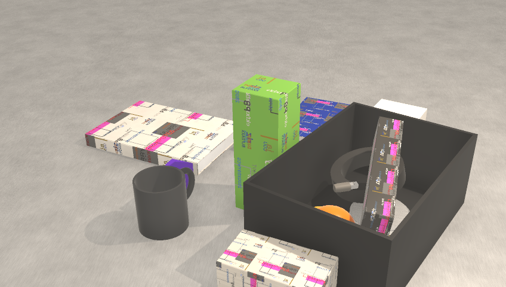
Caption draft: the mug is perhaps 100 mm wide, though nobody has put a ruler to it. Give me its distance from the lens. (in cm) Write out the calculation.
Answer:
Actual size ≈ 7.1 cm
Endpoints: (135, 202), (187, 202)
Size in pixels = 187 − 135 = 52 px
Focal length ≈ 560 px
Distance from the camera = focal length × actual size ÷ size in pixels = 560 × 7.1 ÷ 52 = 76.5 cm
